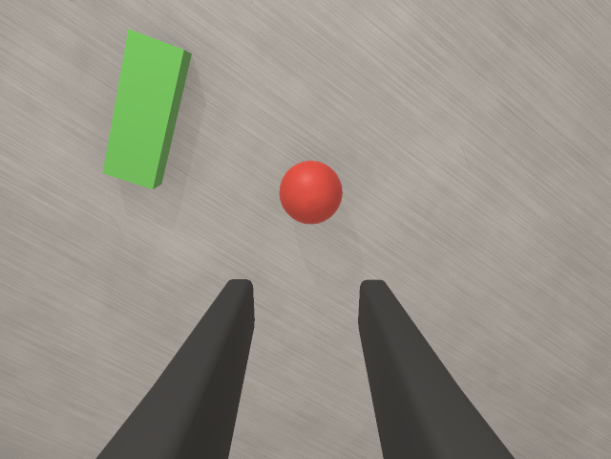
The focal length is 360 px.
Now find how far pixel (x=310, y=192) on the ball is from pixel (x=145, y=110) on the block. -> ~0.109 m
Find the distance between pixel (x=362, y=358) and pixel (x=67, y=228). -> ~0.24 m
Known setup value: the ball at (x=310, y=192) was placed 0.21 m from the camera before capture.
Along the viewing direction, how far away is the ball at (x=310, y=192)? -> 0.21 m
